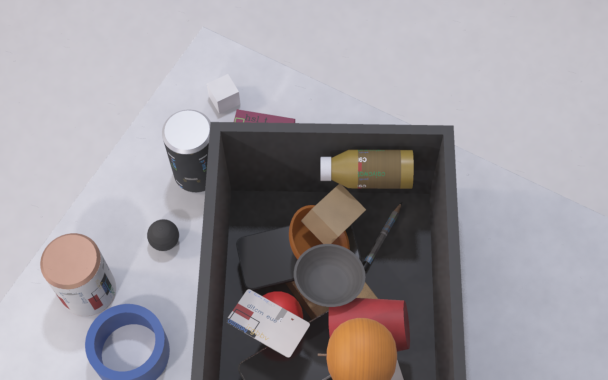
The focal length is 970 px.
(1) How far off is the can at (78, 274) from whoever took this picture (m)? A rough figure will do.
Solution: 1.18 m
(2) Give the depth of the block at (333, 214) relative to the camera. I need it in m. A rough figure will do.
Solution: 1.19 m
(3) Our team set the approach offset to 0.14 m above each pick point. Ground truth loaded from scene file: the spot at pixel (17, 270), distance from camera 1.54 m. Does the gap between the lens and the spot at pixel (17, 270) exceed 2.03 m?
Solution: no
